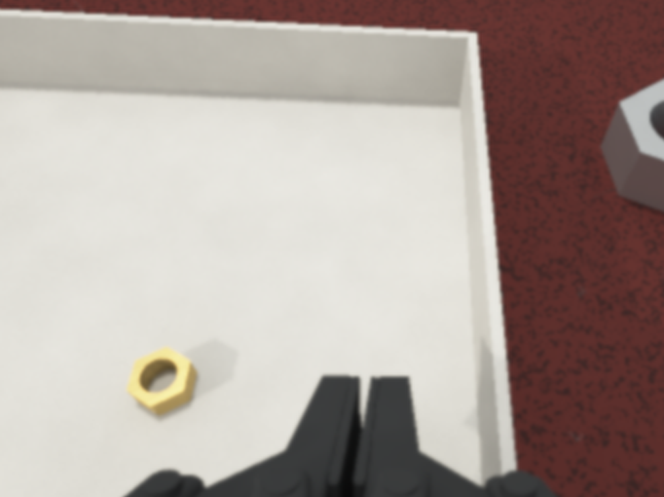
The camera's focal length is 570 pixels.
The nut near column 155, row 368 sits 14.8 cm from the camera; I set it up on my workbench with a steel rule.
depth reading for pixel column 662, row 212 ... 16.9 cm
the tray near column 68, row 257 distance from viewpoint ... 17.3 cm
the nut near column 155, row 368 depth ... 14.8 cm
